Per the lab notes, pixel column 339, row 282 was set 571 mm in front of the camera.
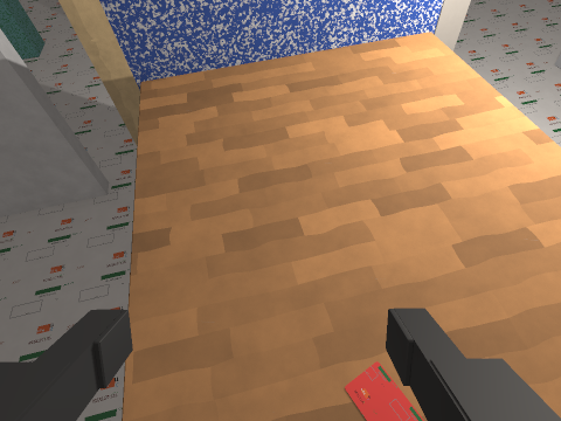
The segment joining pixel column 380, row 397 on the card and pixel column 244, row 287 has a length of 266 mm.
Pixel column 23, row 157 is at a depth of 1467 mm.
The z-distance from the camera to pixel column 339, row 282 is 571 mm.
